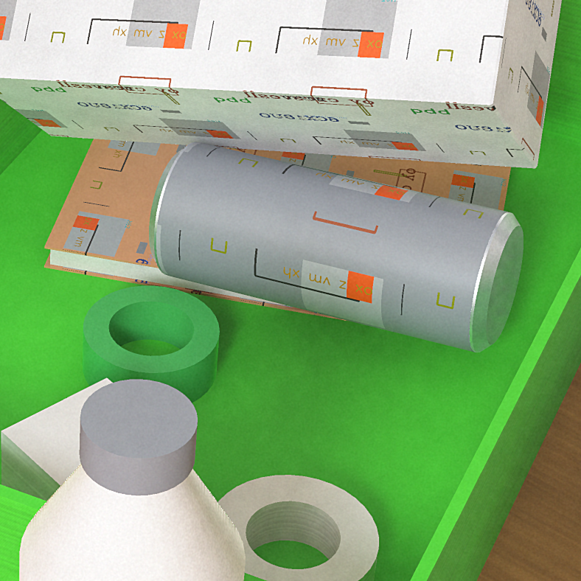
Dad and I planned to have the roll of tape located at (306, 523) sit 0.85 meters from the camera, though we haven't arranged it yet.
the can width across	0.05 meters.
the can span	0.14 meters.
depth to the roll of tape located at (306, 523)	0.72 meters.
